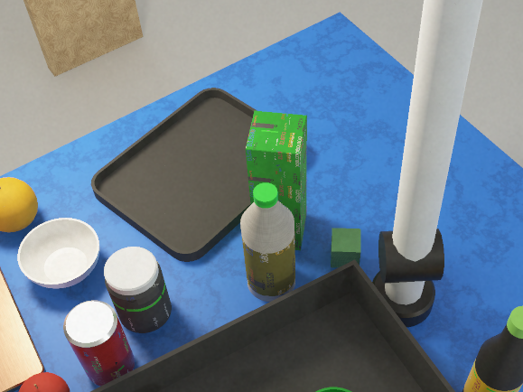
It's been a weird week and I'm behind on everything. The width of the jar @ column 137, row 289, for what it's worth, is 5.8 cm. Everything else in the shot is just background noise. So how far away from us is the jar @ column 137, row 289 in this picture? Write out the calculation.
True size ≈ 5.8 cm, as given
Edges: (111, 298), (164, 281)
Apparent size = sqrt((164 - 111)^2 + (298 - 281)^2) = 56 px
Focal length ≈ 750 px
Distance = focal length * true size / apparent size = 750 * 5.8 / 56 = 77.7 cm
